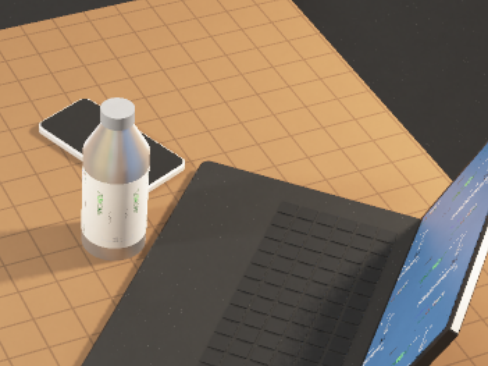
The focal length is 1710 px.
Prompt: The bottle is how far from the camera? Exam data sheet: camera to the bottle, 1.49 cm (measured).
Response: 1.49 cm can't be right. It looks like about 1.49 meters.

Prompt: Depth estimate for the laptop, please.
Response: approx. 1.49 meters

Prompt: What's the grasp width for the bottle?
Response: approx. 0.06 meters

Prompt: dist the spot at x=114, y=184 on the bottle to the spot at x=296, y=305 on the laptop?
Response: approx. 0.19 meters

